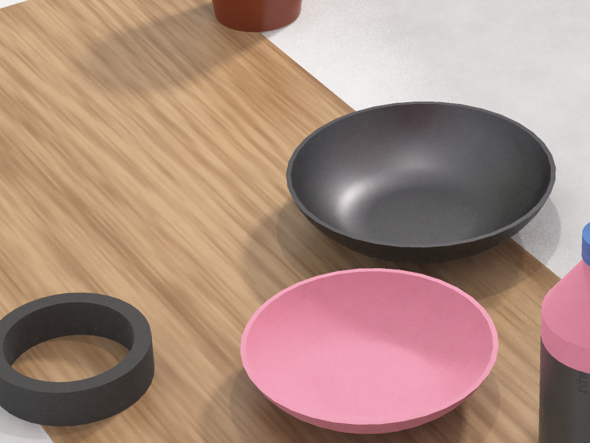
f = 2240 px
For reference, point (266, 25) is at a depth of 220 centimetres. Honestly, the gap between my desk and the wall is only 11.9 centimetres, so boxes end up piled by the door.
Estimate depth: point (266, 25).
220 centimetres
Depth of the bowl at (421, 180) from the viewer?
195.9 centimetres
